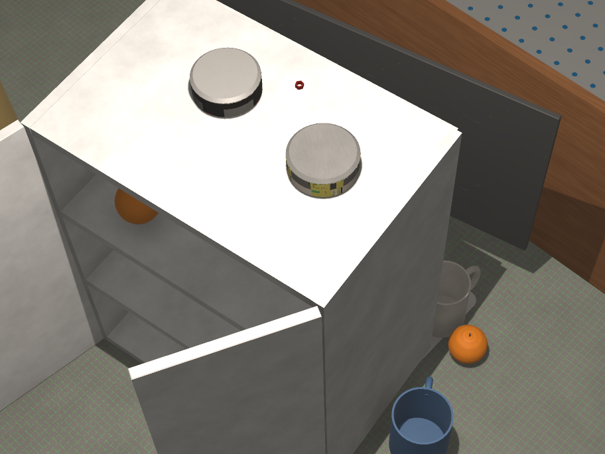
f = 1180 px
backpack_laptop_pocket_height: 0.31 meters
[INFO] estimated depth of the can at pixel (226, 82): 1.39 meters
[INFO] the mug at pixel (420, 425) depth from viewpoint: 1.78 meters
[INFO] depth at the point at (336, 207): 1.33 meters
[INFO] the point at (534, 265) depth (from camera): 1.93 meters
